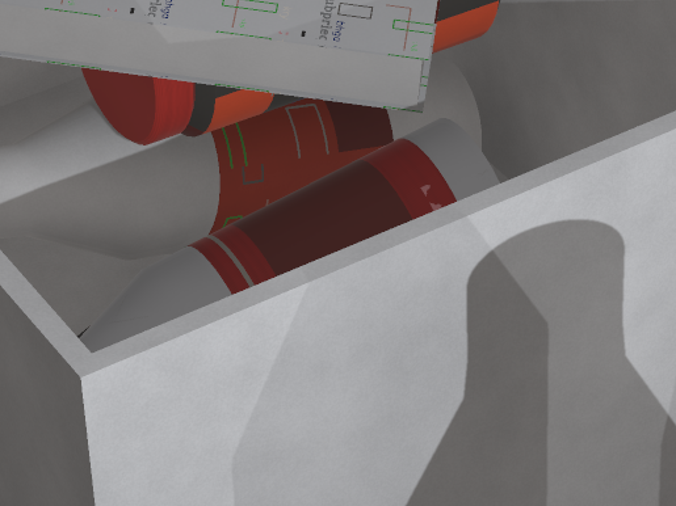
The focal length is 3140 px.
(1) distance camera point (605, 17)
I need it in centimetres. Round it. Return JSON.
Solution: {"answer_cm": 109}
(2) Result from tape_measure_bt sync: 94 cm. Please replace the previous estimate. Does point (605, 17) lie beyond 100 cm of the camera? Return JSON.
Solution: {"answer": false}
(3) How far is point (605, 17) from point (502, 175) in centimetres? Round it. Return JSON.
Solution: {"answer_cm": 11}
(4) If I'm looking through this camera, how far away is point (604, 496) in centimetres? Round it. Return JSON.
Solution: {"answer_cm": 80}
